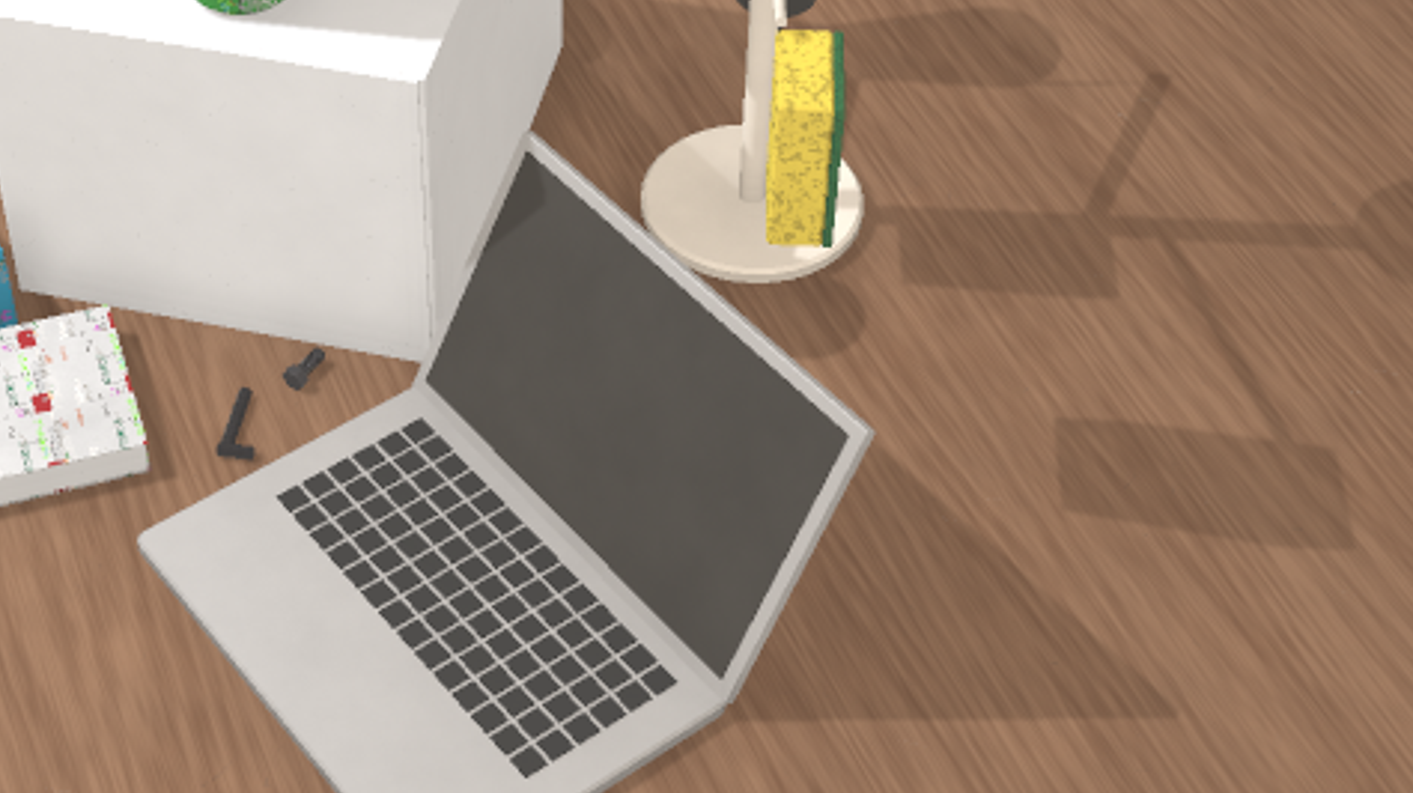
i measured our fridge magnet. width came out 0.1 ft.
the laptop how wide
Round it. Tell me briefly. It measures about 1 ft.
